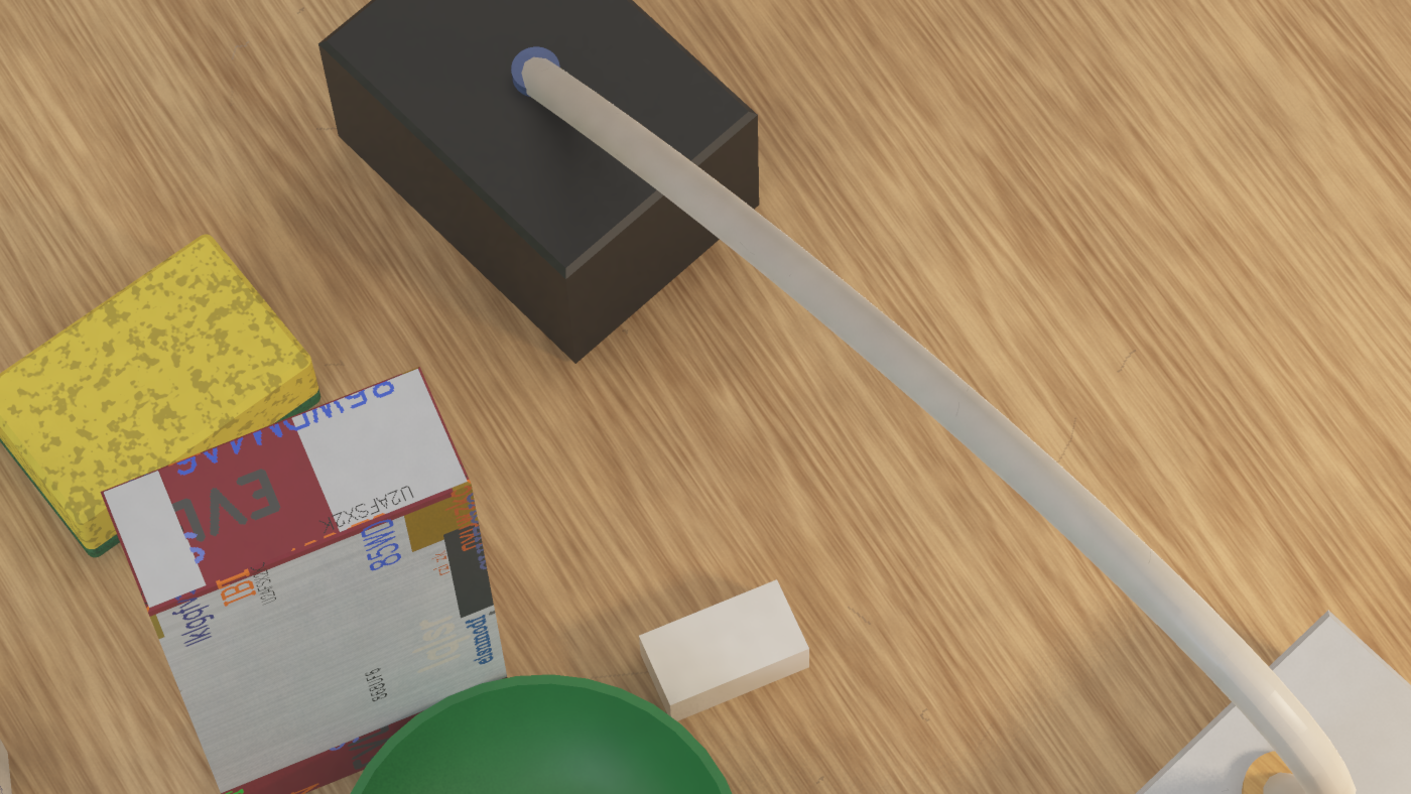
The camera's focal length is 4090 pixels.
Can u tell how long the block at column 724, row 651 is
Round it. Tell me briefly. About 0.05 m, I think.
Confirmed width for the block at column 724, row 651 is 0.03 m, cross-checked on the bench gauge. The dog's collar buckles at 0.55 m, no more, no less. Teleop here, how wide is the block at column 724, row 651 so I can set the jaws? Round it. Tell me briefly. 0.03 m wide.
